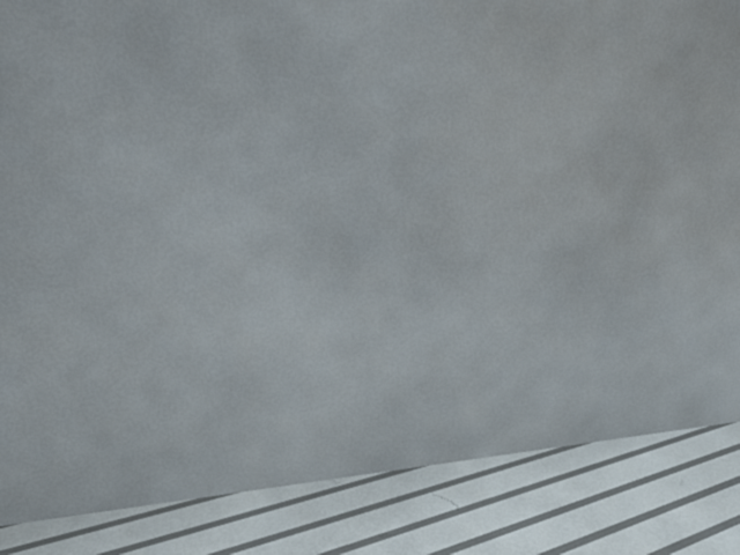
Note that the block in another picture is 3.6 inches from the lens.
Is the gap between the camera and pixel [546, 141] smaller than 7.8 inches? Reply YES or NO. YES
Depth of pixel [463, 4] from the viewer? 5.9 inches
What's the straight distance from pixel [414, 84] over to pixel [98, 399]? 4.9 inches
